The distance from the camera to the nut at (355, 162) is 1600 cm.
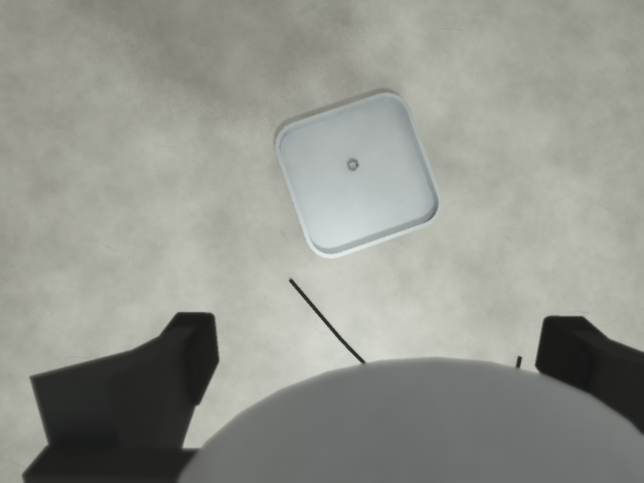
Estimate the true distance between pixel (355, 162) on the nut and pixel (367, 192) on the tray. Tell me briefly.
My estimate is 3 cm.

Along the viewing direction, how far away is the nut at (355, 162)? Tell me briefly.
Roughly 37.3 cm. The 1600 cm figure must have the wrong number or unit.

